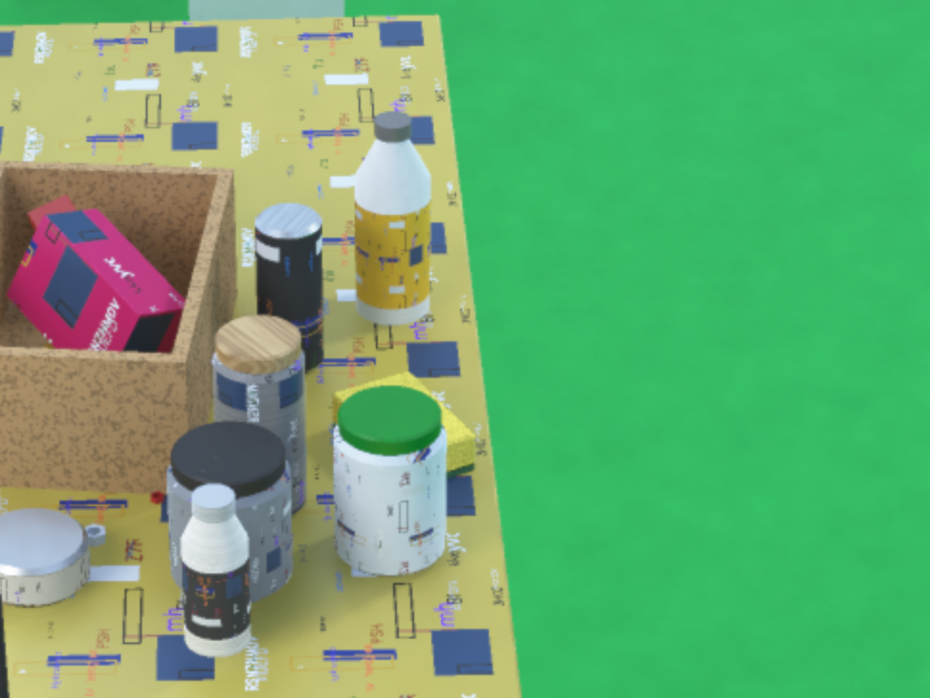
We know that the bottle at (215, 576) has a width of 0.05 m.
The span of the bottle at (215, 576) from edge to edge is 0.05 m.
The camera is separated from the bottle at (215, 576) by 2.55 m.
